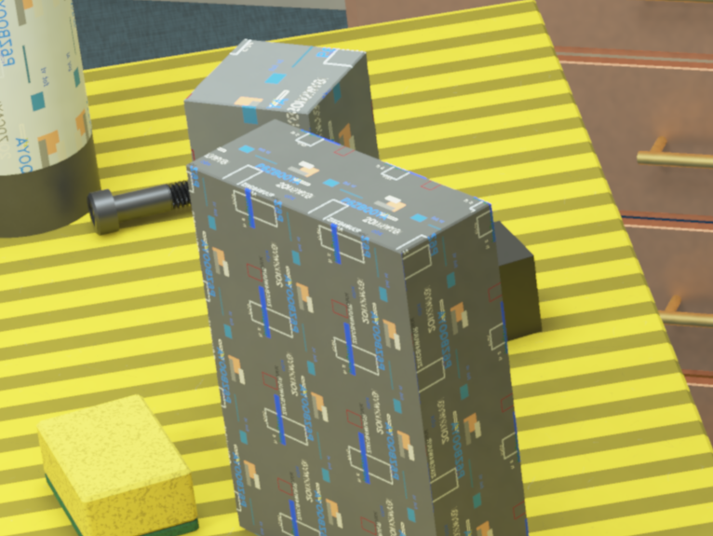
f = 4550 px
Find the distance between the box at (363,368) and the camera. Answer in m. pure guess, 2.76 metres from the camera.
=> Estimated at 2.13 metres.
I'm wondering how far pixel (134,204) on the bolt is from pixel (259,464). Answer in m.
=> Close to 0.36 metres.
